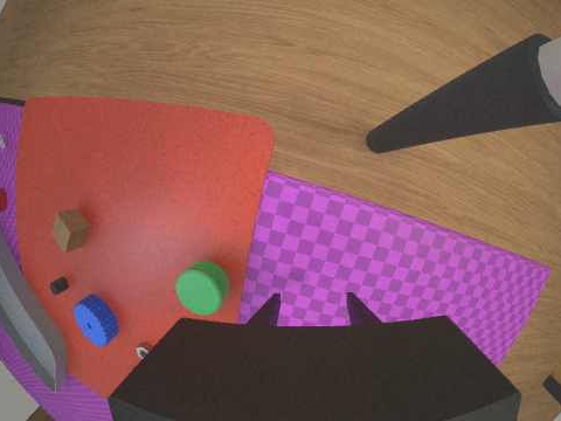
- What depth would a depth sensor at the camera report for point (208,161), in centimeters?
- ~17 cm
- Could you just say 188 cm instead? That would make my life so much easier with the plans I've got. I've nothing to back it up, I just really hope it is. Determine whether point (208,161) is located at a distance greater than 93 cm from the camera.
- nope
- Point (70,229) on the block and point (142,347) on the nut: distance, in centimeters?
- ~13 cm
